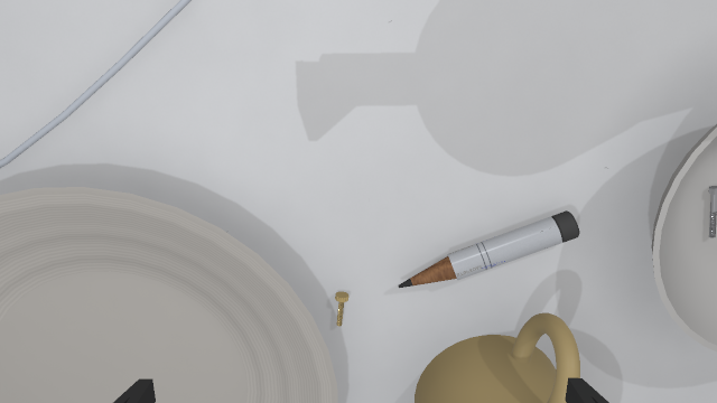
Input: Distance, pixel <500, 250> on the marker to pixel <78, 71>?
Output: Straight line: 8.6 inches.
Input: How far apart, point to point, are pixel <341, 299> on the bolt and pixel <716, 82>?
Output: Estimated: 8.4 inches.
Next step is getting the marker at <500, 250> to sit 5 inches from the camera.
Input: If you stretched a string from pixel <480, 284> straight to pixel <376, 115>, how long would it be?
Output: Around 4.3 inches, point to point.
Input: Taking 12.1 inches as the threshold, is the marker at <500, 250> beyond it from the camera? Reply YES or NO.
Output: NO
